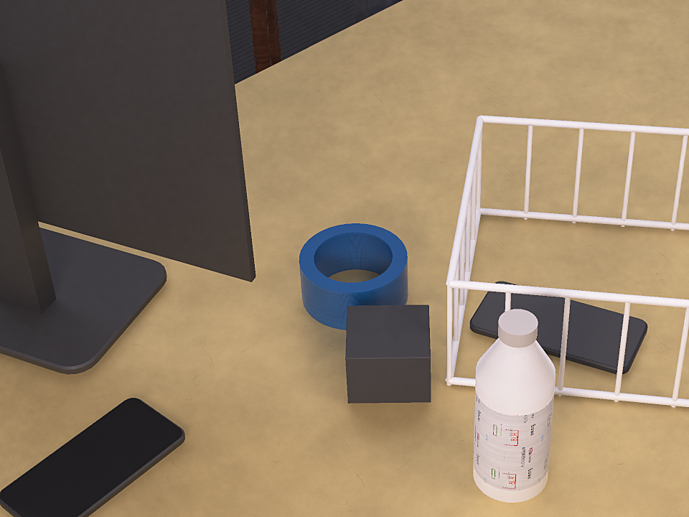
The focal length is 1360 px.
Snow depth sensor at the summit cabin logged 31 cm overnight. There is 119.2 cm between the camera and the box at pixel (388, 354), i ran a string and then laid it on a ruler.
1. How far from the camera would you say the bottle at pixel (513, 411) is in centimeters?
around 106.2 cm
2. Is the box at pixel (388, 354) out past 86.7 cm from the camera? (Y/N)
Y
